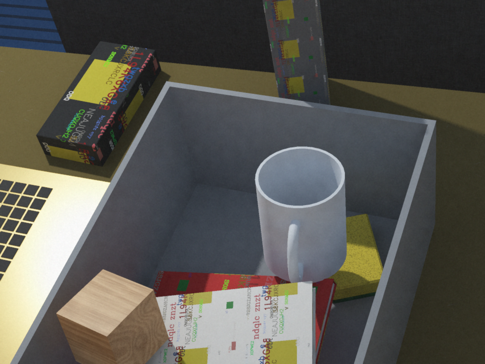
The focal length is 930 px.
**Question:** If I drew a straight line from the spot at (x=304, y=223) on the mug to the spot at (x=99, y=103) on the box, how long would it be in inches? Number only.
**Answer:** 17.6

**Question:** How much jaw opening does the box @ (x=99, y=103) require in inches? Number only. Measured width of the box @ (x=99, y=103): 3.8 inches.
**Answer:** 3.8

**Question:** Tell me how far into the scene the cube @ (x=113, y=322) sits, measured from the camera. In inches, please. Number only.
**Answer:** 32.2

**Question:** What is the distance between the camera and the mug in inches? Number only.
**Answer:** 34.9

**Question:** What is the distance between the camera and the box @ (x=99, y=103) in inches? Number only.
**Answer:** 48.6

